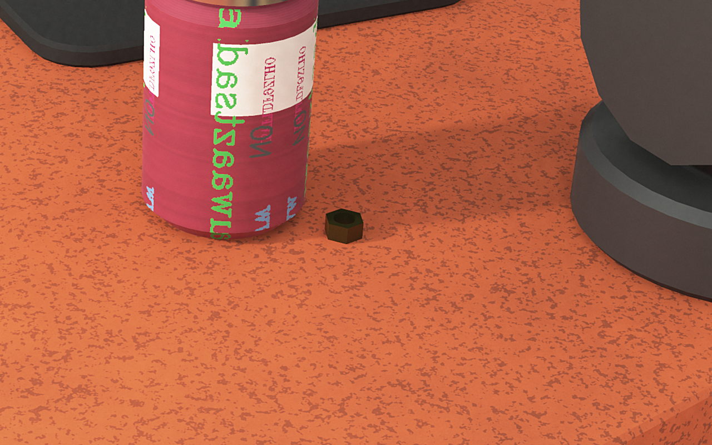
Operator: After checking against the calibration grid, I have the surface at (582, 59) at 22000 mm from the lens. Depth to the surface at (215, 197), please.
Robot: roughly 670 mm
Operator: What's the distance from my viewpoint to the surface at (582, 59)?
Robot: I think there's been a mix-up: it looks like 844 mm, not 22000 mm.
